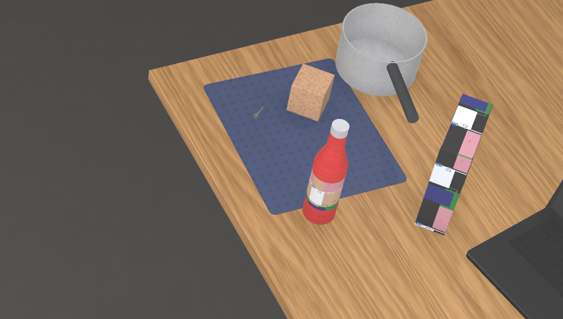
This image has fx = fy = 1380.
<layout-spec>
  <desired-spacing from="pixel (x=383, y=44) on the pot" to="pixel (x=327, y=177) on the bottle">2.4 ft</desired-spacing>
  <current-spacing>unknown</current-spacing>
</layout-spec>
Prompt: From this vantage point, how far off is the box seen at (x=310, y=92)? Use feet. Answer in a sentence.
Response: The range from the camera to the box seen at (x=310, y=92) is 8.5 ft.

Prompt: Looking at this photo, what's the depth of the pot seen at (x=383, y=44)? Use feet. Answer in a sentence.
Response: In camera coordinates, the pot seen at (x=383, y=44) has a depth of 9.2 ft.

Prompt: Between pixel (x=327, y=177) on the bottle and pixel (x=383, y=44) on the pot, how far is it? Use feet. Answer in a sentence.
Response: In the real scene, pixel (x=383, y=44) on the pot and pixel (x=327, y=177) on the bottle are separated by 1.7 ft, point to point.

